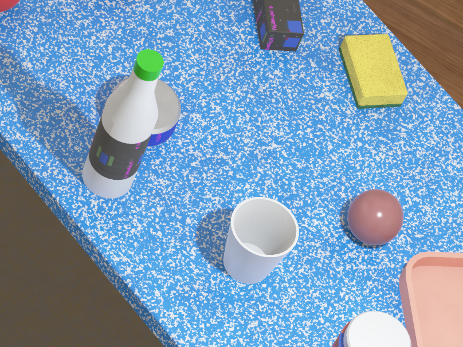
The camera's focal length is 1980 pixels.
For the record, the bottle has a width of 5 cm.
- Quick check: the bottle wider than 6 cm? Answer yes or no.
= no
